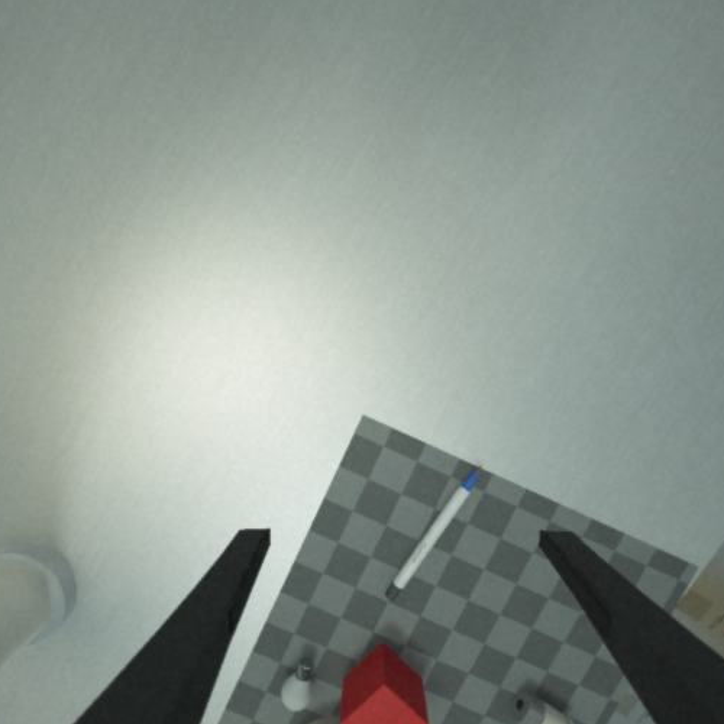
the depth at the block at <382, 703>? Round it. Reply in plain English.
15 in, roughly.
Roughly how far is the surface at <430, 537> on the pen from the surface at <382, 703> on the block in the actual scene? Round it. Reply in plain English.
5 in or so.
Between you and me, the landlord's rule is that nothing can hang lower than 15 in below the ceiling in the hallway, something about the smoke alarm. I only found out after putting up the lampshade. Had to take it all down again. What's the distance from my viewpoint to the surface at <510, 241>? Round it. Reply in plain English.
Looks like 16 in.
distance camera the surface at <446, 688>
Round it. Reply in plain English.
Depth: 17 in.
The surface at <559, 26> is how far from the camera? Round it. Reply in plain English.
The surface at <559, 26> sits about 15 in away.
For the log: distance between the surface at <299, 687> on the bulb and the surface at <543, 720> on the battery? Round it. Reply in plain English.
Close to 8 in.
